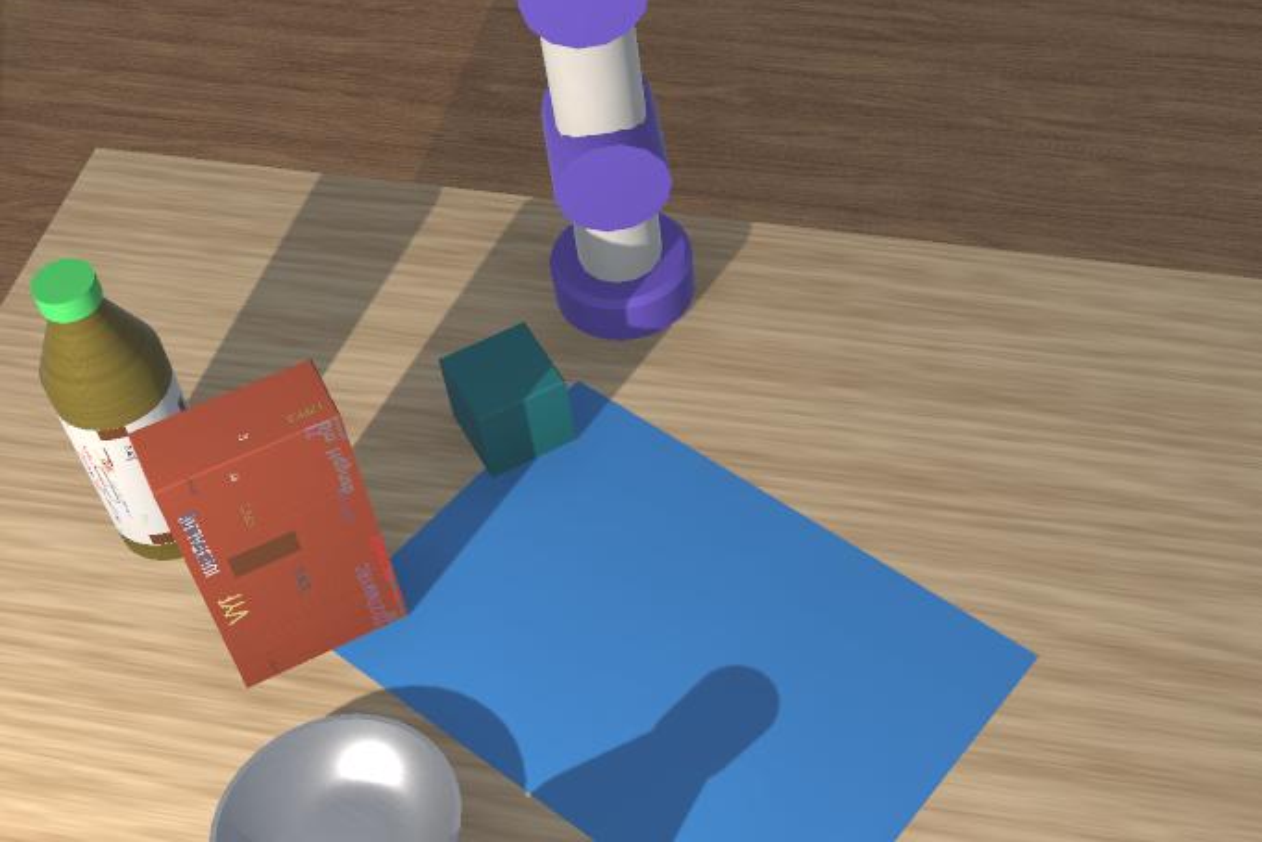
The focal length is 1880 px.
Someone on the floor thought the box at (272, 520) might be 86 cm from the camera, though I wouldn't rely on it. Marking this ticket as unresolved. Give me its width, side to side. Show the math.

Distance from the camera ~ 88.9 cm
Opposite edges: (185, 562), (362, 481)
Size in the image = sqrt((362 - 185)**2 + (562 - 481)**2) = 195 px
True size = distance from the camera * size in the image / focal length = 88.9 * 195 / 1880 = 9.2 cm
